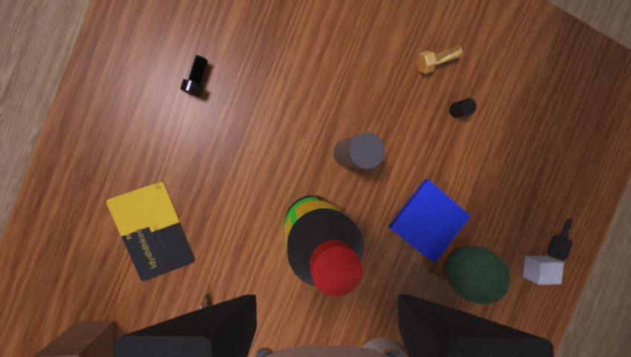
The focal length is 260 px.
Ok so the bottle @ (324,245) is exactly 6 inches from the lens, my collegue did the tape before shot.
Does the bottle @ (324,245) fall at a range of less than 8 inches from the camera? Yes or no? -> Yes.
